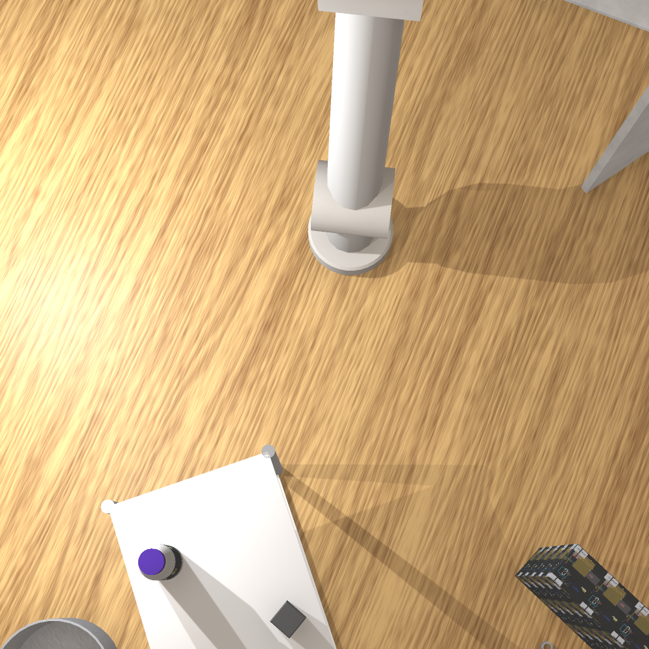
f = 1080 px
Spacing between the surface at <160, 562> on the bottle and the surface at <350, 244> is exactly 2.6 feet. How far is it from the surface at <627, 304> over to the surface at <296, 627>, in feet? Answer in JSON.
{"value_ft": 3.2}

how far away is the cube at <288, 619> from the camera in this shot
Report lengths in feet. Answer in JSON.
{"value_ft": 5.6}

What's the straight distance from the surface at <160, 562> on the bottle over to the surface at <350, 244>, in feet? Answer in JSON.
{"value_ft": 2.6}

